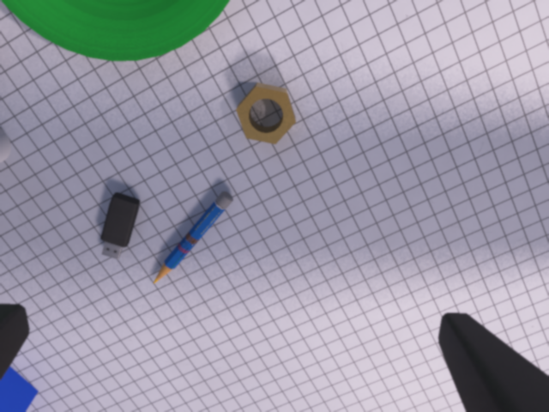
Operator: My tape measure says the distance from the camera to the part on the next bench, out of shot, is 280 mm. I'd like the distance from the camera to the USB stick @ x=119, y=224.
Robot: 340 mm
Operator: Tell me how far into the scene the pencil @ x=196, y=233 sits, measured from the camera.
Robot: 343 mm
